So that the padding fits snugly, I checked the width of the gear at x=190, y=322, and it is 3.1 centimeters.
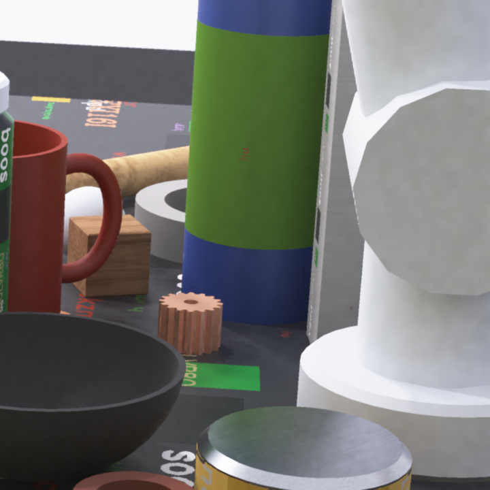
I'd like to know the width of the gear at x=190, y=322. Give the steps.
Real size = 3.1 cm (from the question)
So the width is 3.1 cm.
